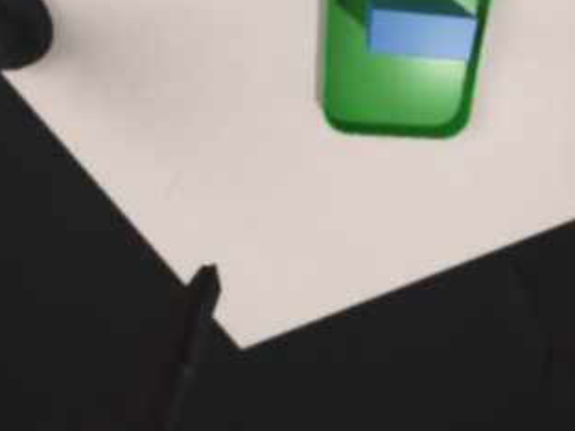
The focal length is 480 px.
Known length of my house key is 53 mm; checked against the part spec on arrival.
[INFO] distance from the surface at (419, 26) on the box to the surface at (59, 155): 1547 mm.
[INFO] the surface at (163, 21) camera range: 446 mm.
